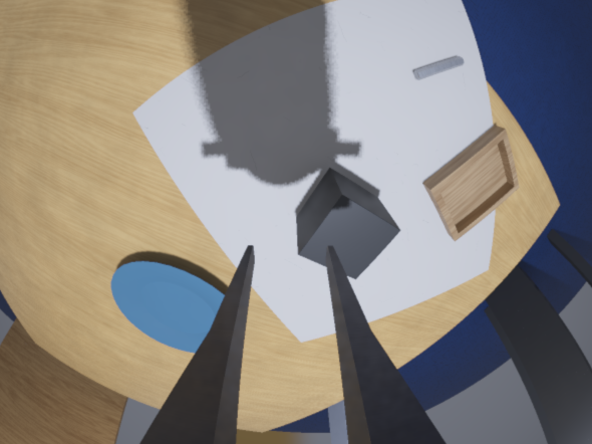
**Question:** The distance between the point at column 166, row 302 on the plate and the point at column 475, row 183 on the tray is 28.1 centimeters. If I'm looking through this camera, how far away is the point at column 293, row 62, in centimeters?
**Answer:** 10.7 centimeters.

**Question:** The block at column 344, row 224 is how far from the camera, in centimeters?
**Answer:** 11.3 centimeters.

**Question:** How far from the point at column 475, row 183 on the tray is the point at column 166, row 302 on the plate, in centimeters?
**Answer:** 28.1 centimeters.

